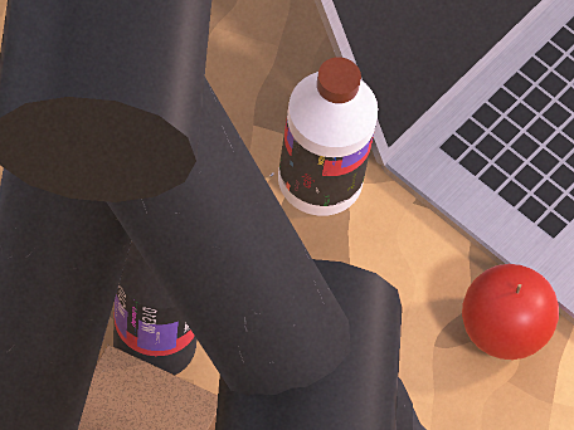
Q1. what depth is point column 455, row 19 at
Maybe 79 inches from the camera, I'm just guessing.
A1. roughly 75.6 inches

